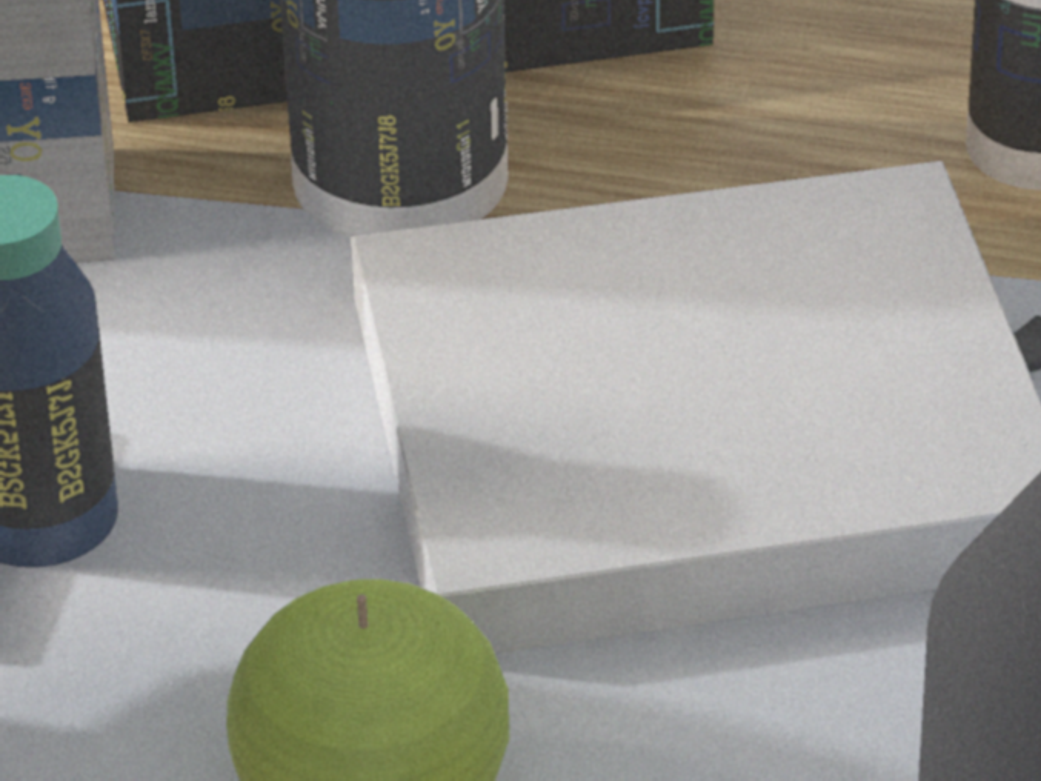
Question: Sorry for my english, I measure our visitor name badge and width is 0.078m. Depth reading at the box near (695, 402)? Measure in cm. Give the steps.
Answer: Physical span ≈ 19.0 cm
Opposite edges: (389, 450), (1021, 357)
Span in pixels = √((1021 - 389)² + (450 - 357)²) = 639 px
Focal length ≈ 4230 px
Distance from the camera = focal length · physical span / span in pixels = 4230 · 19.0 / 639 = 125.8 cm
